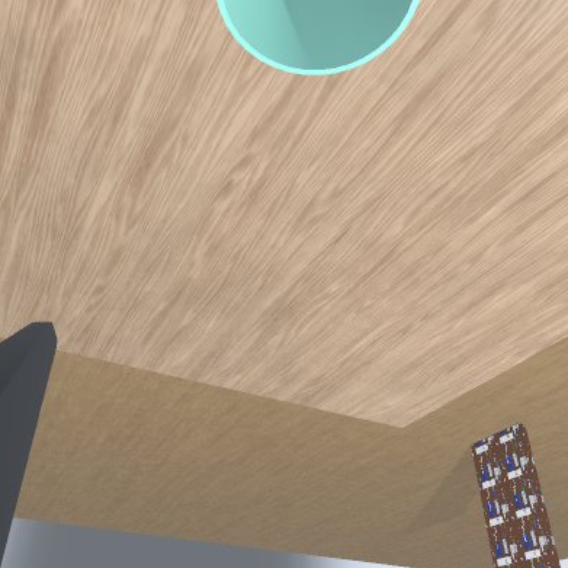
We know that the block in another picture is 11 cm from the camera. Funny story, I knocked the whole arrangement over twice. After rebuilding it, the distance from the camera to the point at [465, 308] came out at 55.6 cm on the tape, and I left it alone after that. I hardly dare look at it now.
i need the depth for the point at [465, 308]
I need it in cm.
55.6 cm
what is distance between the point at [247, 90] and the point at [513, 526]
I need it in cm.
220.7 cm
